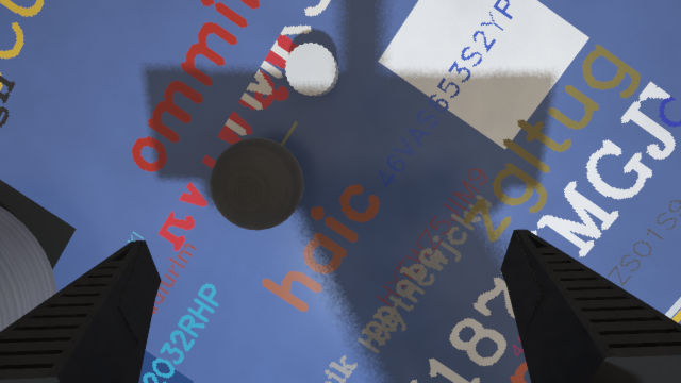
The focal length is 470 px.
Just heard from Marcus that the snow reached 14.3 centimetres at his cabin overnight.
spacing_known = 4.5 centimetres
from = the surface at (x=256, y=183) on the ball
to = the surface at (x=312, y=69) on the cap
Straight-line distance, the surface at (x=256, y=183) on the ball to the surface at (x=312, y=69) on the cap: 4.5 centimetres.
